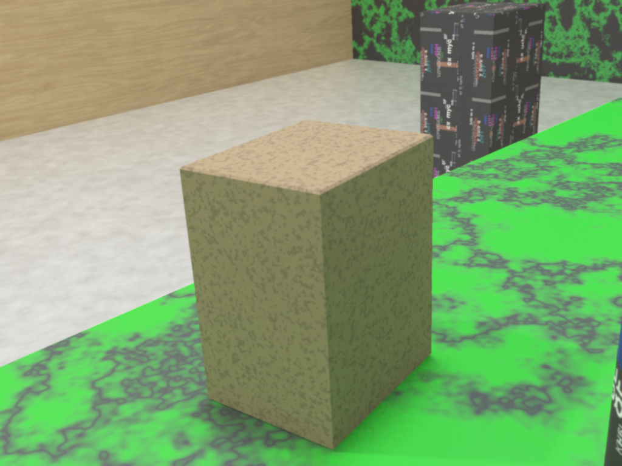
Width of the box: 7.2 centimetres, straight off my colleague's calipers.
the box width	7.2 centimetres.
